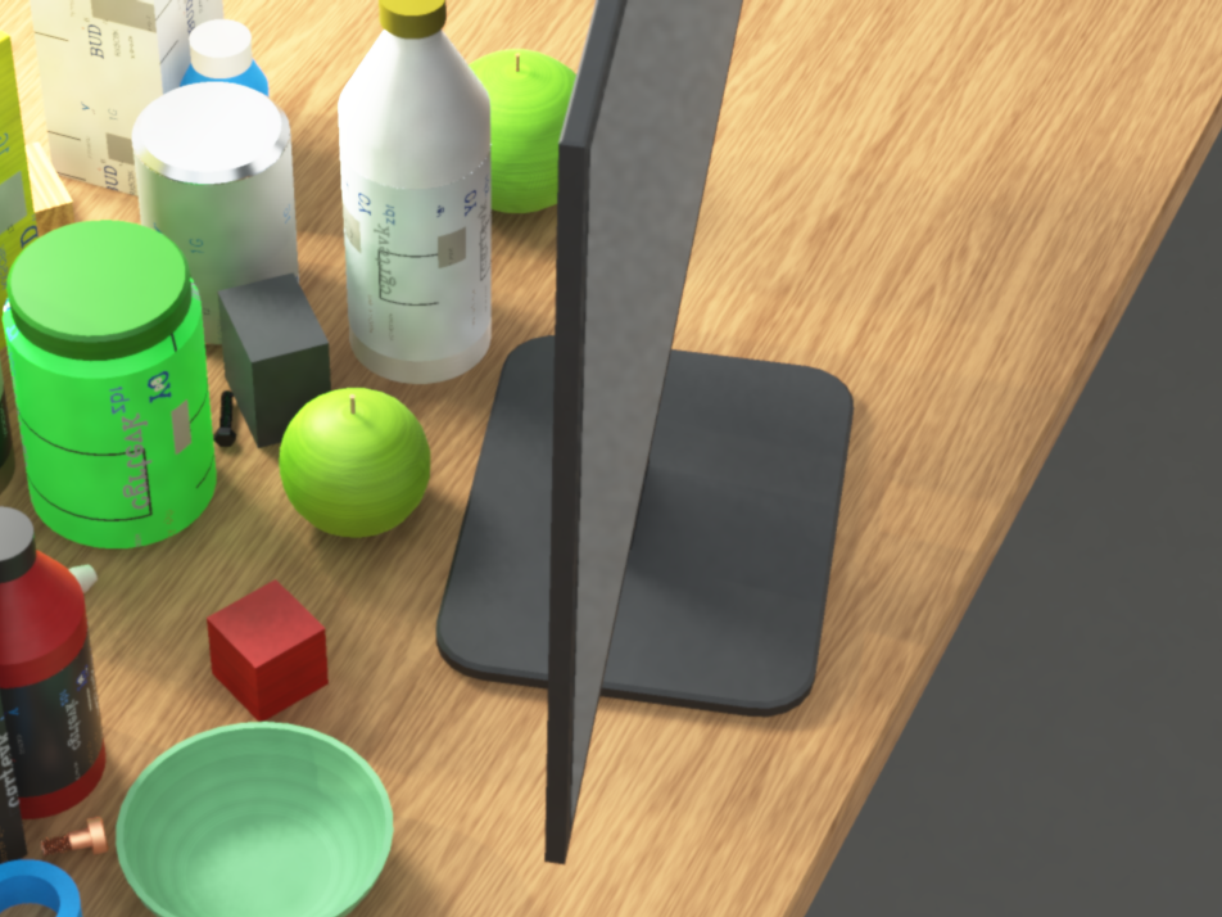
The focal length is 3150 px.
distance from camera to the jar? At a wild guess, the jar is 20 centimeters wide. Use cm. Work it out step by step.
Actual span ≈ 8.4 cm
Opposite edges: (15, 397), (206, 370)
Span in the image = sqrt((206 - 15)^2 + (397 - 370)^2) = 193 px
Depth = focal length * actual span / span in the image = 3150 * 8.4 / 193 = 137.1 cm
